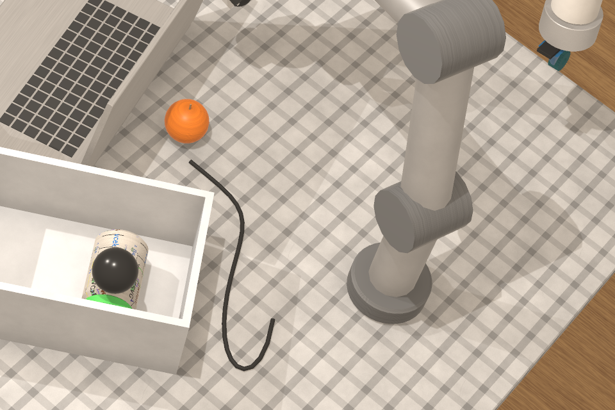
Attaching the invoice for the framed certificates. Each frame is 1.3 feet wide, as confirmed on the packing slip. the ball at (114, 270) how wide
Just about 0.2 feet.
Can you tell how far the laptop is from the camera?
7.7 feet or so.
